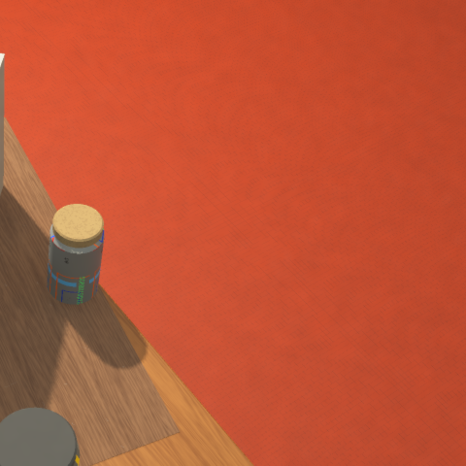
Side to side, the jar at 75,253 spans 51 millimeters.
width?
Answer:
51 millimeters.
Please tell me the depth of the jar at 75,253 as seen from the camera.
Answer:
912 millimeters.
